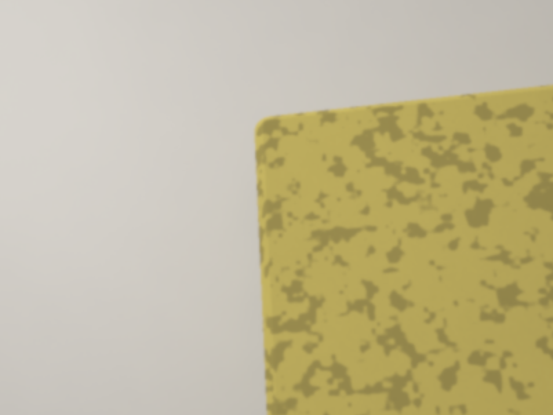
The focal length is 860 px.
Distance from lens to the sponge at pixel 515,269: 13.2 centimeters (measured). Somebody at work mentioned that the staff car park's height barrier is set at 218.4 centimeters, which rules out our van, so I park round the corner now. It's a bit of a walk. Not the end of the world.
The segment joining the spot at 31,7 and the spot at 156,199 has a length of 5.9 centimeters.
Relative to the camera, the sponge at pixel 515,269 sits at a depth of 13.2 centimeters.
